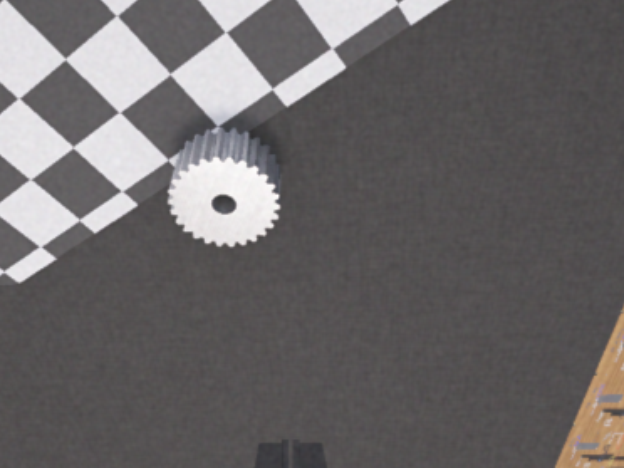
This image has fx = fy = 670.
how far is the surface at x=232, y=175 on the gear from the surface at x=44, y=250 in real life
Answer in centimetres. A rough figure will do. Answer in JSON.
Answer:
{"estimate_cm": 9}
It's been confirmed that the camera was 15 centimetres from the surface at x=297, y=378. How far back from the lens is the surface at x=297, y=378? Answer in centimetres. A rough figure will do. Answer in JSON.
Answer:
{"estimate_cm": 15}
